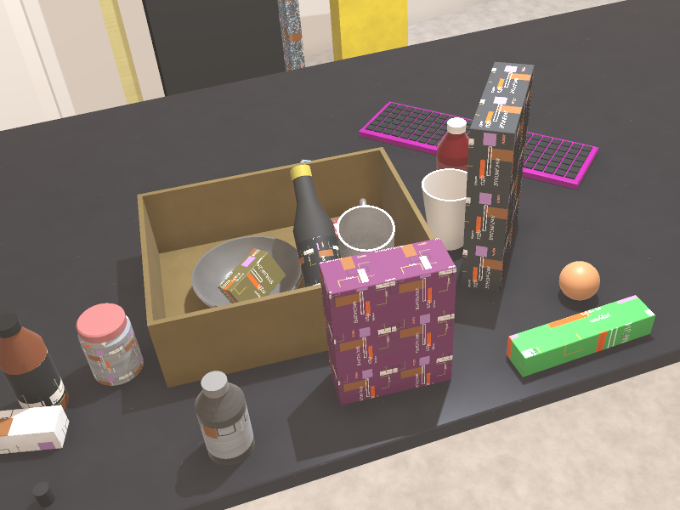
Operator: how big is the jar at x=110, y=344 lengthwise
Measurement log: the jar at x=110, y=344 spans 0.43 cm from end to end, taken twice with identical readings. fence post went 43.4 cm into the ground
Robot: That 0.43 cm doesn't fit this picture. I'd estimate 11.1 cm.
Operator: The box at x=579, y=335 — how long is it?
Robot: approximately 20.5 cm
